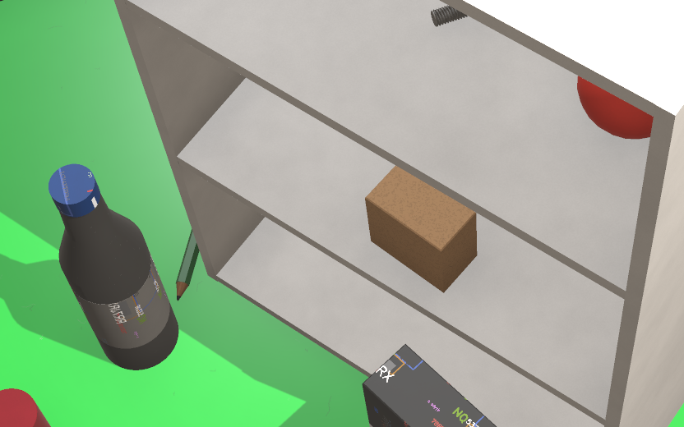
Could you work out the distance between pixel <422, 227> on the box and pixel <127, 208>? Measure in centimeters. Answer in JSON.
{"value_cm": 38}
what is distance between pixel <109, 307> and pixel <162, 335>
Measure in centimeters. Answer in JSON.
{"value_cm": 8}
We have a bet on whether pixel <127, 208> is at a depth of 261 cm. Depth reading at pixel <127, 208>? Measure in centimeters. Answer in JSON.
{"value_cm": 132}
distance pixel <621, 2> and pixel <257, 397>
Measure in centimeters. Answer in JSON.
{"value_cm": 60}
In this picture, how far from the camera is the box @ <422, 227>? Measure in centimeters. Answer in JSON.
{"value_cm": 101}
